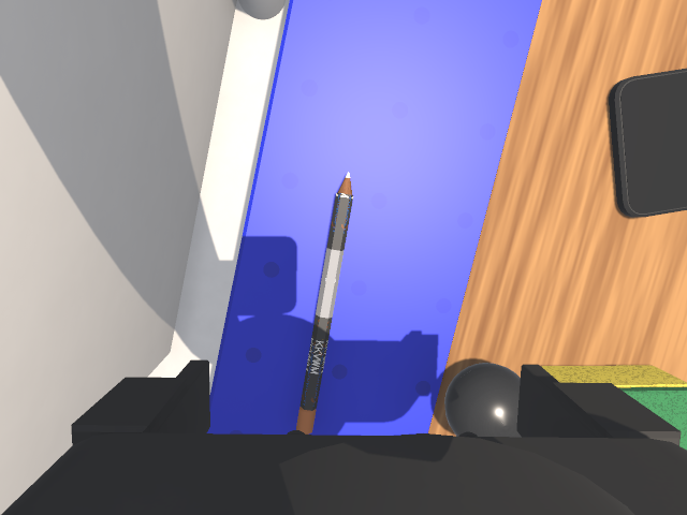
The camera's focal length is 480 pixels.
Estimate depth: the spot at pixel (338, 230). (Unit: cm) Approximately 24 cm.
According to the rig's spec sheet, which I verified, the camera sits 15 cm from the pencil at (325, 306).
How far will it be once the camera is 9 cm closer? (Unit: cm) 6 cm.
